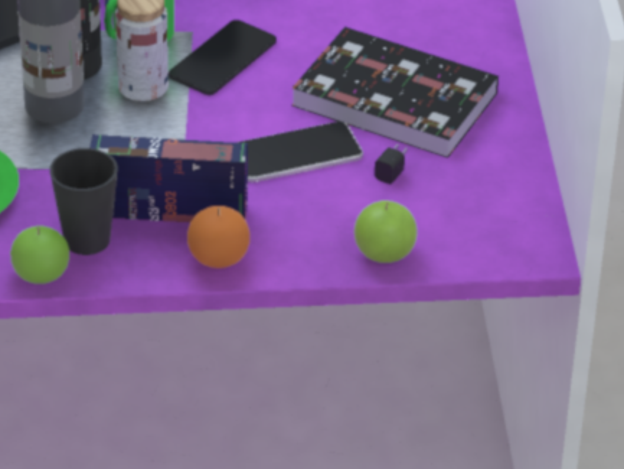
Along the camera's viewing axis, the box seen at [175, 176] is 3.11 metres out.
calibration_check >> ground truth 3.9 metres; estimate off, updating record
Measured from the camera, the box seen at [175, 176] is 3.9 metres away.
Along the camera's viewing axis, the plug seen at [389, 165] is 4.01 metres out.
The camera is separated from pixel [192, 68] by 4.23 metres.
